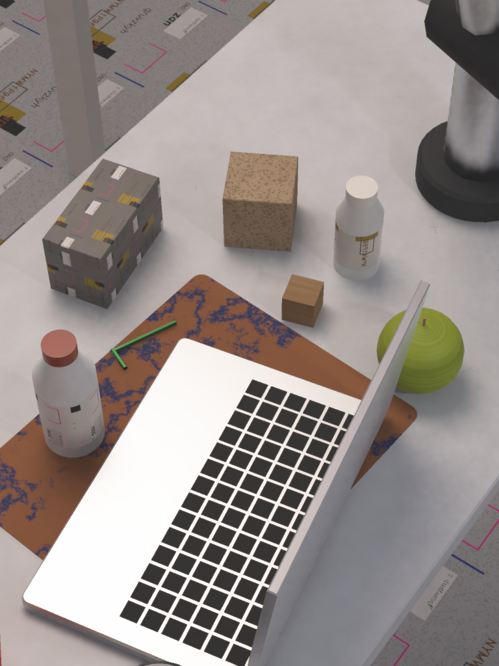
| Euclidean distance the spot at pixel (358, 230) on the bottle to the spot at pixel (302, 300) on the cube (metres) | 0.085 |
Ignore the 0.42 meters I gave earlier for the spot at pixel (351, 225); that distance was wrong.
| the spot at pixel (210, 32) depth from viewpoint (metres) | 3.098 |
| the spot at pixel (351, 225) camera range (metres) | 1.354 |
